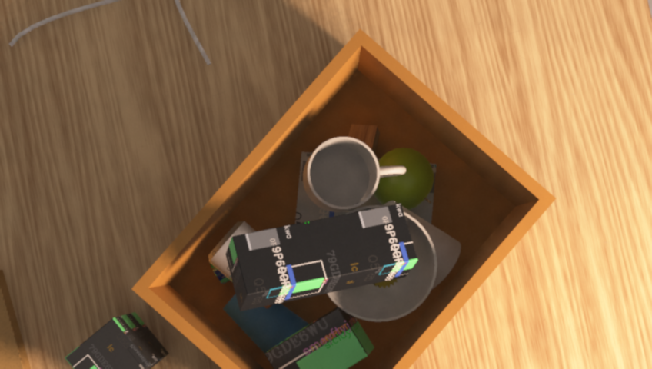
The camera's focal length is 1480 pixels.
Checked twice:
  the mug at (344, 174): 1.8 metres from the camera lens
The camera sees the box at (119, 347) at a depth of 1.7 metres.
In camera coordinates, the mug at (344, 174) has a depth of 1.8 metres.
